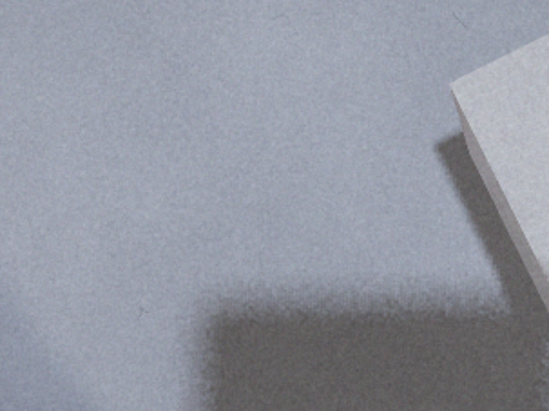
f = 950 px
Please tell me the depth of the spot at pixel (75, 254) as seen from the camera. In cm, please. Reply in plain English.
Somewhere near 16.6 centimeters.
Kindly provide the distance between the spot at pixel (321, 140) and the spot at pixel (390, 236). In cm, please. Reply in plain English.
They're about 2 centimeters apart.
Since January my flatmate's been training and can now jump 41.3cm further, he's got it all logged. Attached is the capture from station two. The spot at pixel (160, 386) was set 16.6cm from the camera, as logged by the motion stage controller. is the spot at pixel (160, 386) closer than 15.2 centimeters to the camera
No
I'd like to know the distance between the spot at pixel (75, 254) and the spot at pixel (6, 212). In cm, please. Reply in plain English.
Straight line: 1.7 centimeters.
